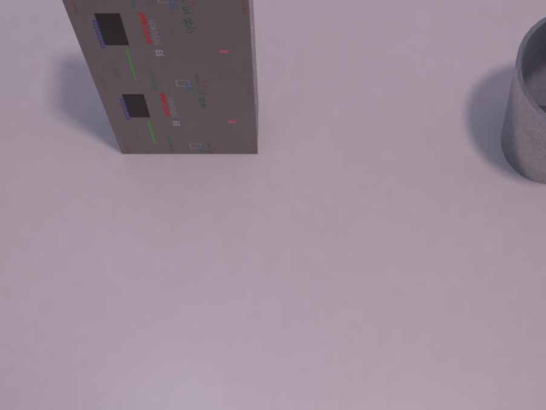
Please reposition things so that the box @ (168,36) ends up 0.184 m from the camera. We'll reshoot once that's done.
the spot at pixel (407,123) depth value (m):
0.627
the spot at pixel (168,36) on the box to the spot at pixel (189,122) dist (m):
0.102
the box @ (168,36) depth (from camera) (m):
0.48
